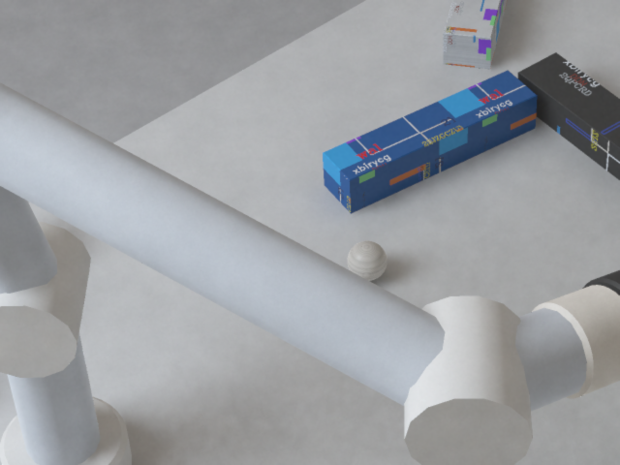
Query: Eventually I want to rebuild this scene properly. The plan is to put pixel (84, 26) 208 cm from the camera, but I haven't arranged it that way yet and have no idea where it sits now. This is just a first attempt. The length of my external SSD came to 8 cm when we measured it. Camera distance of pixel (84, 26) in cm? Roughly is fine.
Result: 288 cm.
